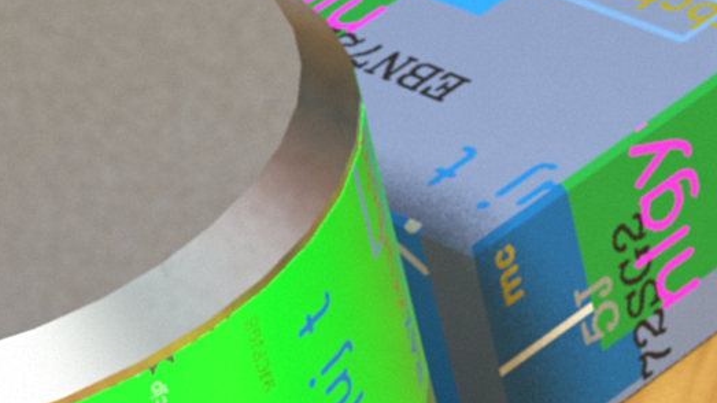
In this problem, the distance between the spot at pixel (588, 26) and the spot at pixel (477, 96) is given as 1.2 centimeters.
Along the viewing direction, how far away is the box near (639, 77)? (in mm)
449 millimeters
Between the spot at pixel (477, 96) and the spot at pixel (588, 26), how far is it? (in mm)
12 millimeters
